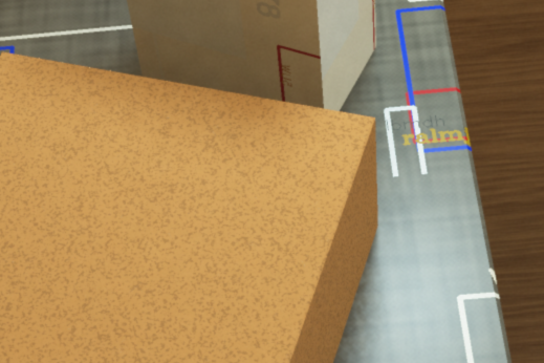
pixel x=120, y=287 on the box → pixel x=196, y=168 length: 2.5 in
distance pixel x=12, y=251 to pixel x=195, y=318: 3.2 in
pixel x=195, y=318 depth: 20.6 in
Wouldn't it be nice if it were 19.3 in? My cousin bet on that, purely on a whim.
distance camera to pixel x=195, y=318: 20.6 in
